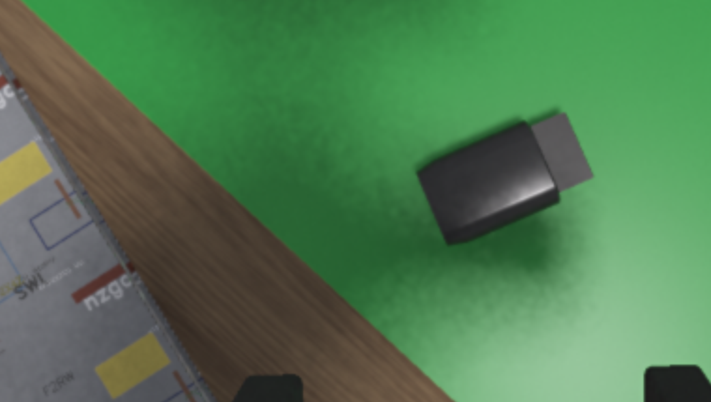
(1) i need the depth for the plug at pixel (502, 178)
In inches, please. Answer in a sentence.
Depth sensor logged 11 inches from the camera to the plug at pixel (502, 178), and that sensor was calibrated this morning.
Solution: The z-distance from the camera to the plug at pixel (502, 178) is 11 inches.
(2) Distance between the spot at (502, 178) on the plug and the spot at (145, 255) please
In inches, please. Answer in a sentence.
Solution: The spot at (502, 178) on the plug and the spot at (145, 255) are 4.4 inches apart.
